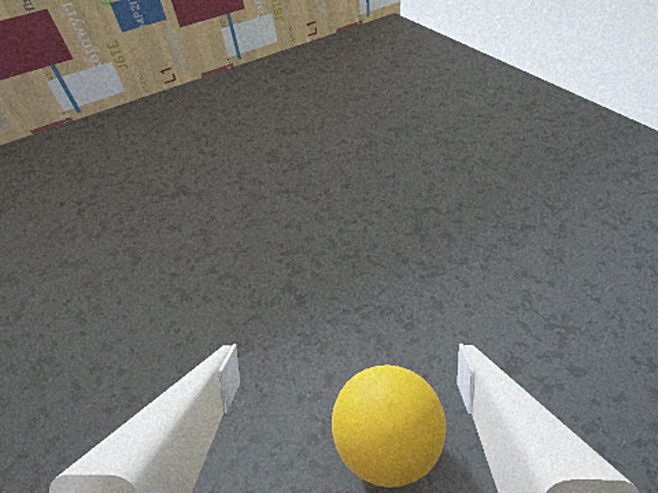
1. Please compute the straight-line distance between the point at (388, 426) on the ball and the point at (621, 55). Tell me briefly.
From the point at (388, 426) on the ball to the point at (621, 55) it is 227.9 cm.
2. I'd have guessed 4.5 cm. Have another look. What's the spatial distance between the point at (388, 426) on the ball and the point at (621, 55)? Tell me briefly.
From the point at (388, 426) on the ball to the point at (621, 55) it is 227.9 cm.
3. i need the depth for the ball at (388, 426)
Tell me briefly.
The ball at (388, 426) has a depth from the camera of 23 cm.
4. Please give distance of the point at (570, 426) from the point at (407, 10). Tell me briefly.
Between the point at (570, 426) and the point at (407, 10), the distance is 263.2 cm.
